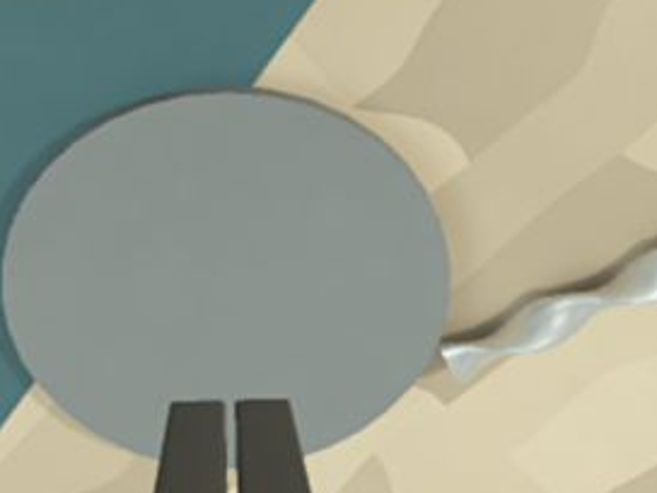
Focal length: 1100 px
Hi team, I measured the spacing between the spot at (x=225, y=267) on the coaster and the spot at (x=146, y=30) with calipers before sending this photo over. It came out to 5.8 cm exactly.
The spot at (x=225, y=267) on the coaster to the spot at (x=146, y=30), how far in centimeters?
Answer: I get 5.8 cm.
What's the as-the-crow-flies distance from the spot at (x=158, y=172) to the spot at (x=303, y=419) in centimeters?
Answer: Straight line: 7.6 cm.
